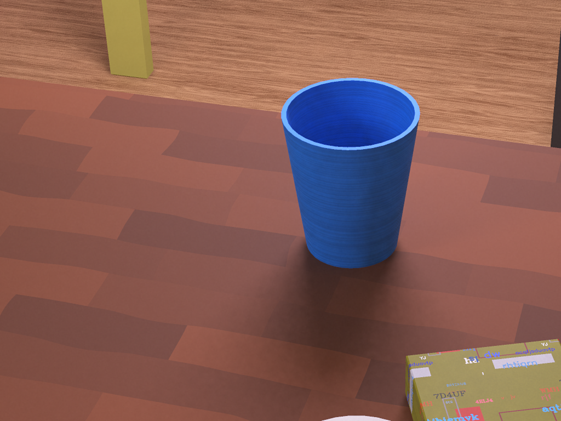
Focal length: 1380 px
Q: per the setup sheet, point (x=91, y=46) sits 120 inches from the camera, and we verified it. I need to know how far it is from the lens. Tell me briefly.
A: It's 120 inches away.
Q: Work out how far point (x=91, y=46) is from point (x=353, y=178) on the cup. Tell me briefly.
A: Straight line: 91.1 inches.
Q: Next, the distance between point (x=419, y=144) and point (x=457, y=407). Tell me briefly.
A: 11.7 inches
